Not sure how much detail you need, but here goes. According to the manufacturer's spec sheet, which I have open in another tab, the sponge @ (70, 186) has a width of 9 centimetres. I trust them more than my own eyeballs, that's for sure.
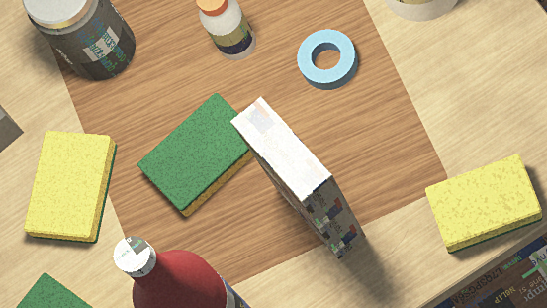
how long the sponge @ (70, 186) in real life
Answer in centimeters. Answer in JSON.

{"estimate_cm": 14}

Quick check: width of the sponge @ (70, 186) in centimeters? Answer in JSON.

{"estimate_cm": 9}

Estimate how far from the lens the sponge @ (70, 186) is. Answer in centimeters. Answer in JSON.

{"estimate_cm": 167}

